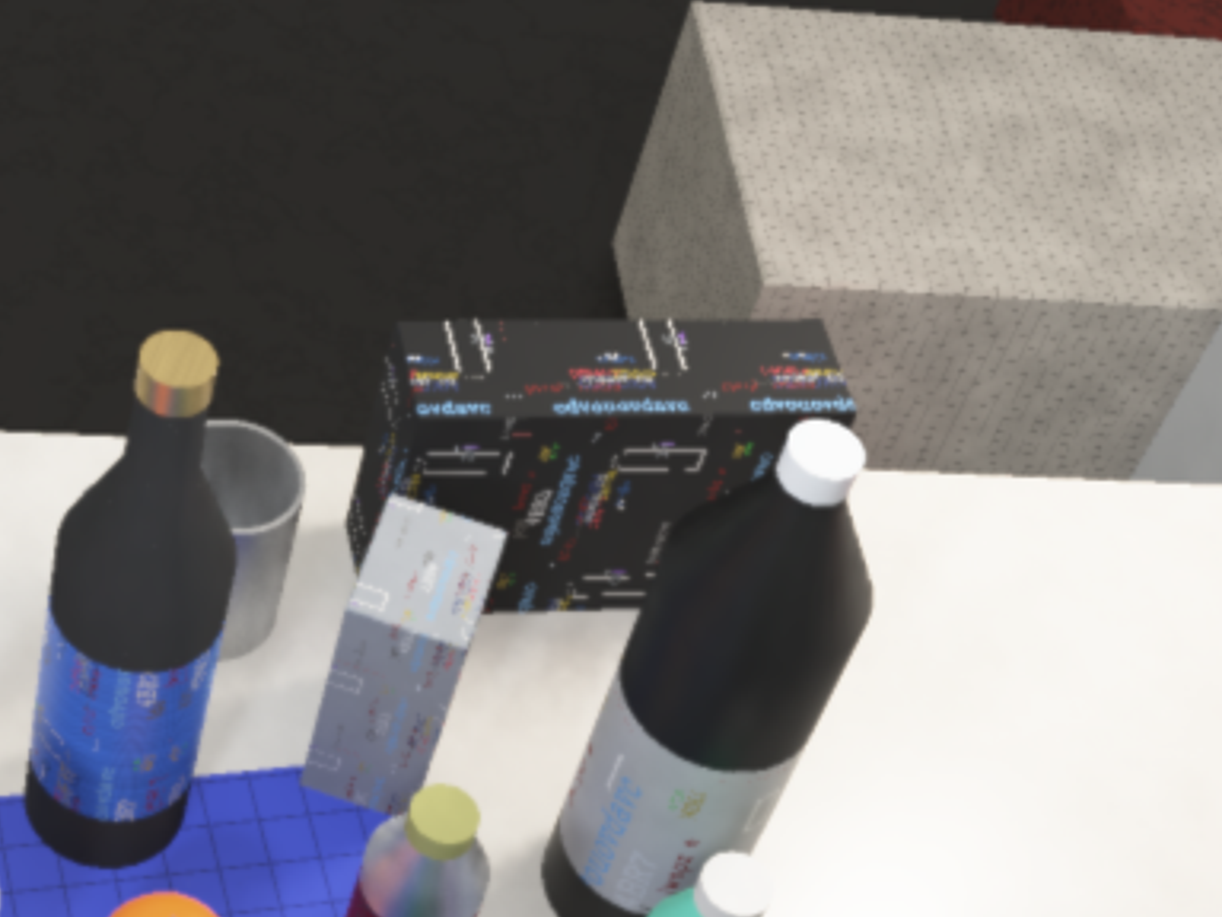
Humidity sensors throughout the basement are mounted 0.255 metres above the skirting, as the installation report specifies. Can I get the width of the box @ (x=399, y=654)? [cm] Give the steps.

Depth ≈ 119.7 cm
Edge pixels: (339, 637), (460, 677)
Size in pixels = √((460 − 339)² + (677 − 637)²) = 127 px
Focal length ≈ 2710 px
Physical size = depth × size in pixels / focal length = 119.7 × 127 / 2710 = 5.6 cm
